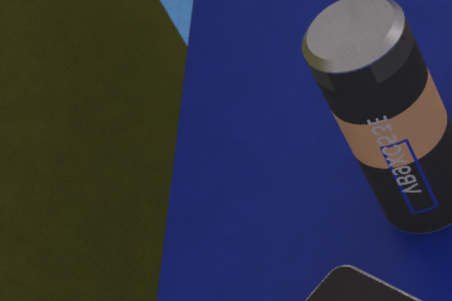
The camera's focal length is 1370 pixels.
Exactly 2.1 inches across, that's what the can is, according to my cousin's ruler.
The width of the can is 2.1 inches.
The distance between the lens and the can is 27.2 inches.
